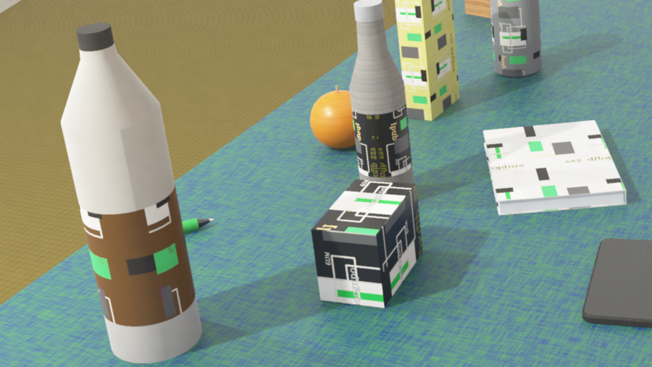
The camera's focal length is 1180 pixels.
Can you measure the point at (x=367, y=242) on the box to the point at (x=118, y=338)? My estimate is 24.8 centimetres.
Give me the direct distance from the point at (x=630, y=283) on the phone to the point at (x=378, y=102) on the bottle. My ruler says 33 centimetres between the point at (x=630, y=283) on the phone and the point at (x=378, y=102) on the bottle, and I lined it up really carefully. It comes to 33 centimetres.
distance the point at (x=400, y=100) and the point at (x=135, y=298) 38.4 centimetres
